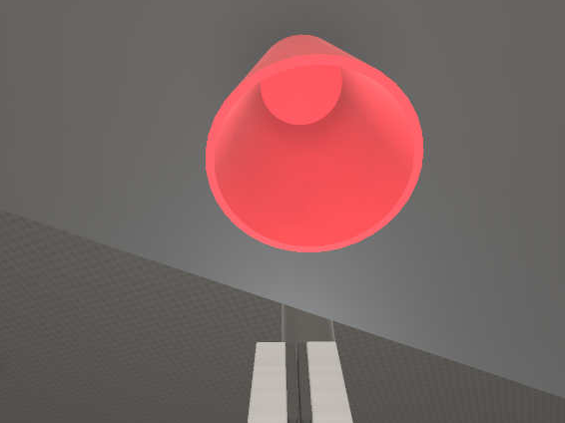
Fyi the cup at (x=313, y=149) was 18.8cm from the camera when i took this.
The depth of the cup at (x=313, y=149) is 18.8cm.
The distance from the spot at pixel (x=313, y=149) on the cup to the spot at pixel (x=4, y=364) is 199.6cm.
